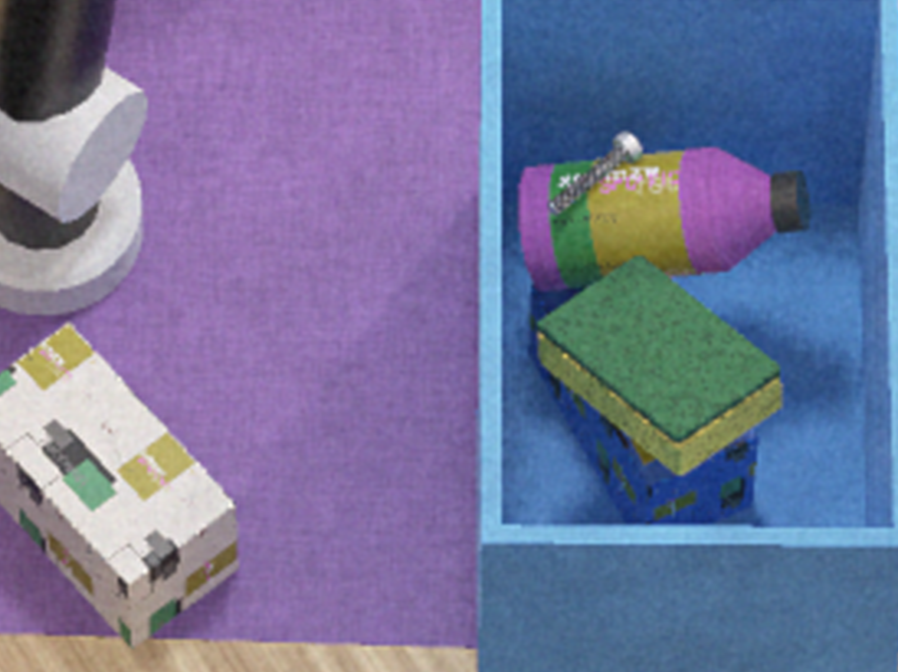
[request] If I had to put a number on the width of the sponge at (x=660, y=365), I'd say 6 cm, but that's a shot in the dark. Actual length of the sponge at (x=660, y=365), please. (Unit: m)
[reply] 0.11
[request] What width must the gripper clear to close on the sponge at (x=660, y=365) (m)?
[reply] 0.07
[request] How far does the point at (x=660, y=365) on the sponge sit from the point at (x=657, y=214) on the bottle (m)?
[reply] 0.08
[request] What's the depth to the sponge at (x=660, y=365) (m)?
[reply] 3.95
